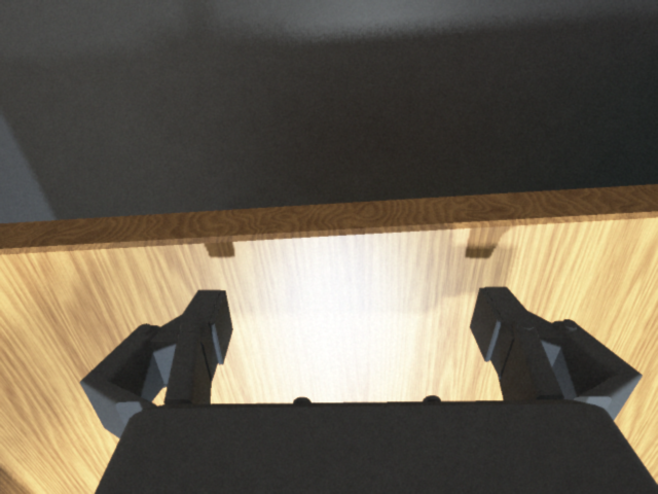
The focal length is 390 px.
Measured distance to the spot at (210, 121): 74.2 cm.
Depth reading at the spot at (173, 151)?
77.4 cm
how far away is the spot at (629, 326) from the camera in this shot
19.7 cm
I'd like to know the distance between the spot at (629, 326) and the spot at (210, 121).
72.2 cm
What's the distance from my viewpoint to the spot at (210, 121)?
74.2 cm
